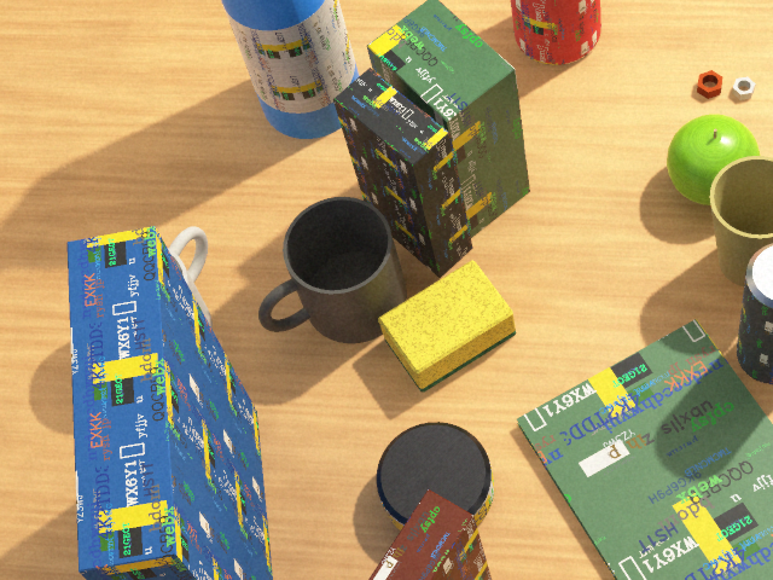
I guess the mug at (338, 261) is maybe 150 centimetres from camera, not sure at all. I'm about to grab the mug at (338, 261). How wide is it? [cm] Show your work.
Distance ≈ 122.6 cm
Opposite edges: (284, 260), (403, 279)
Span in pixels = √((403 - 284)² + (279 - 260)²) = 121 px
Focal length ≈ 1600 px
True span = distance × span in pixels / focal length = 122.6 × 121 / 1600 = 9.3 cm
